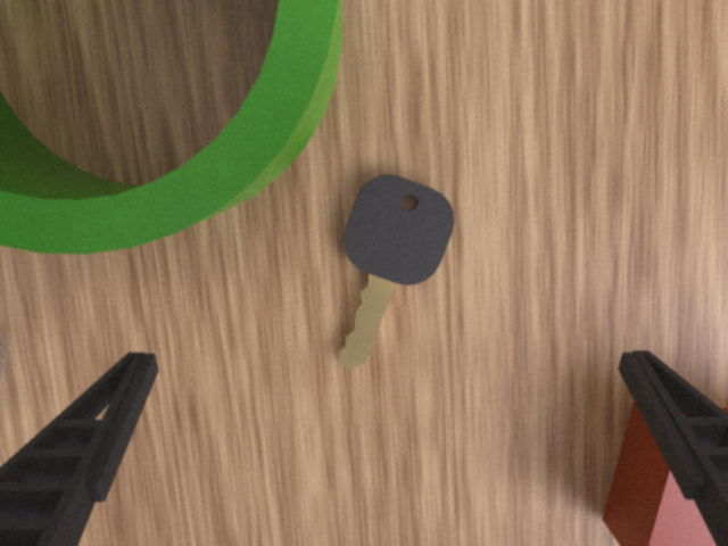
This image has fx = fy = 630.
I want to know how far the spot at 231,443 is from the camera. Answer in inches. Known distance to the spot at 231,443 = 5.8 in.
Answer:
5.8 in.
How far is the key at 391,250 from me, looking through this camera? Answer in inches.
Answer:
5.4 in.
